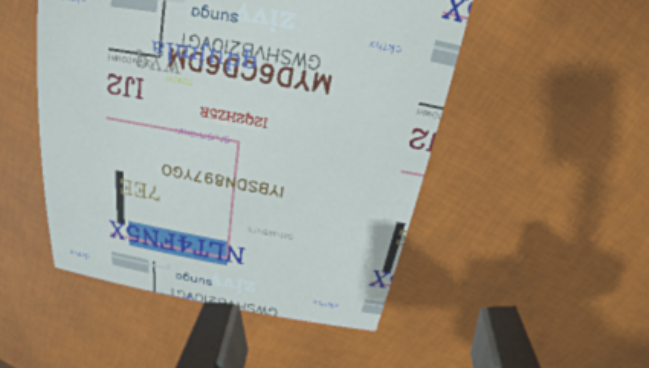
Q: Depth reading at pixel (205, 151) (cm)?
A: 25.5 cm
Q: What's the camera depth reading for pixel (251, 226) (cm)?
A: 27.4 cm
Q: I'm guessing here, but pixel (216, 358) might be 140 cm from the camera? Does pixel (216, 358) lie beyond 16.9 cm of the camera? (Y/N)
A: N
